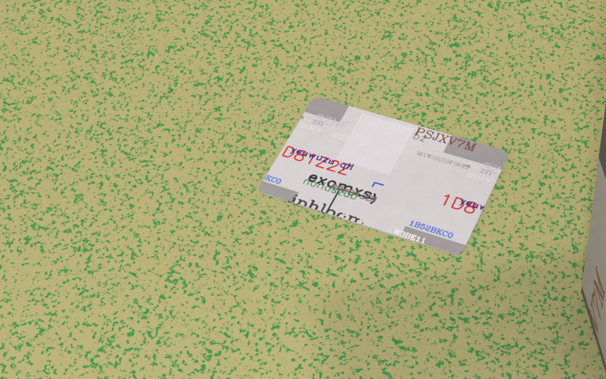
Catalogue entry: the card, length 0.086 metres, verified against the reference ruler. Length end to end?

0.086 metres.

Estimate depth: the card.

0.507 metres.

